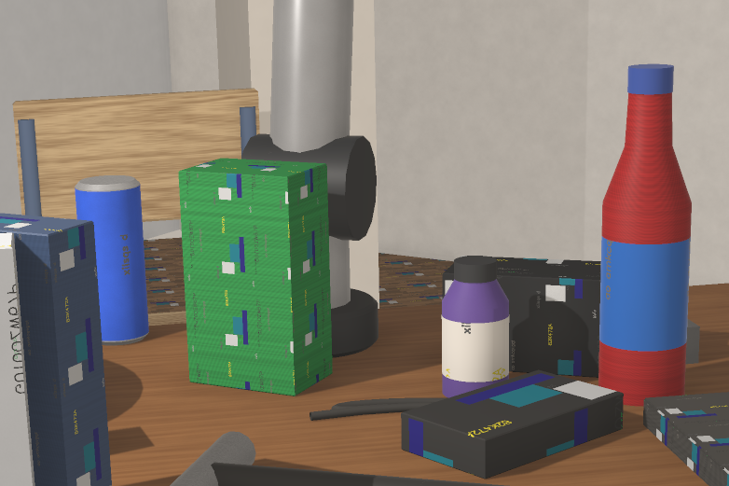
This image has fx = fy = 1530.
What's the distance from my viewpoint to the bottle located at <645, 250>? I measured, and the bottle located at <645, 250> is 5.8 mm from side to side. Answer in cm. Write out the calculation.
5.8 mm can't be right, so I'll go by the picture.
Actual size ≈ 5.8 cm
Opposite edges: (602, 234), (690, 236)
Size in pixels = √((690 − 602)² + (236 − 234)²) = 88 px
Distance = focal length × actual size / size in pixels = 1530 × 5.8 / 88 = 100.8 cm
